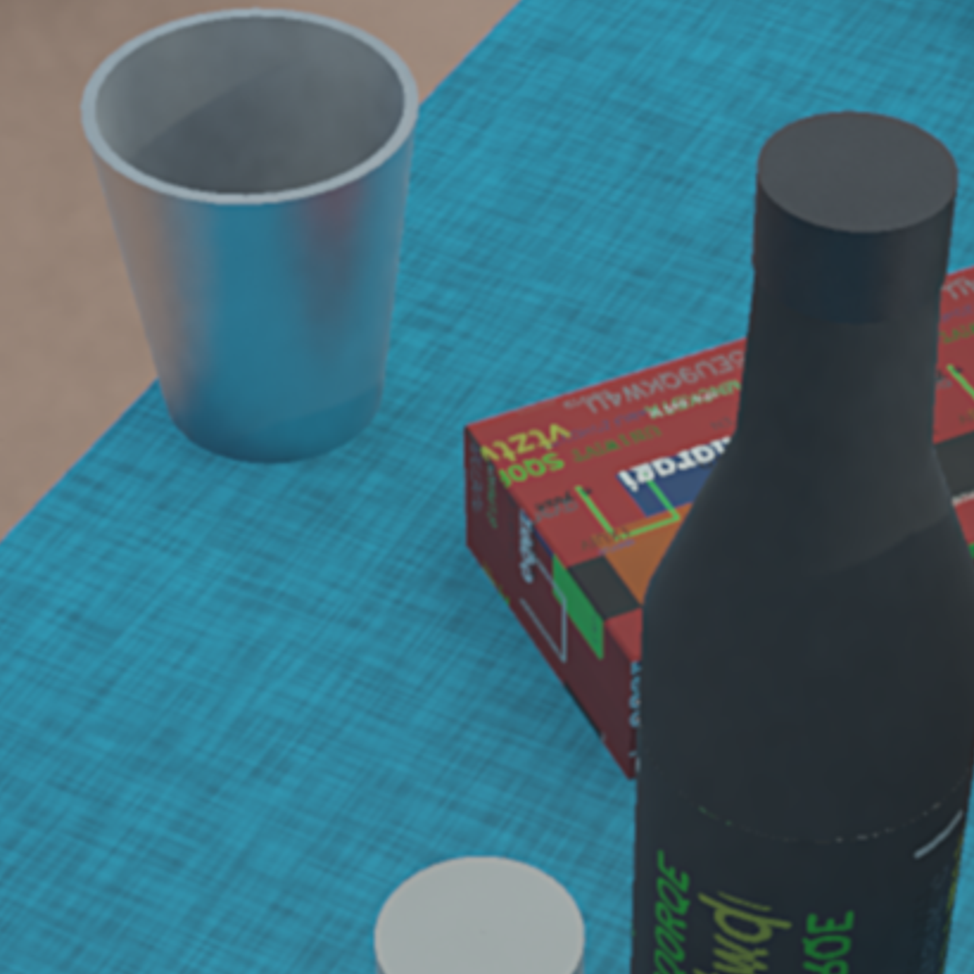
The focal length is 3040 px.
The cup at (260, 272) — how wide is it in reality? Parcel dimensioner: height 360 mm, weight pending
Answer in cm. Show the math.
Depth ~ 70.3 cm
Opposite edges: (129, 273), (405, 191)
Size in the image = sqrt((405 - 129)**2 + (273 - 191)**2) = 288 px
Physical size = depth * size in the image / focal length = 70.3 * 288 / 3040 = 6.7 cm
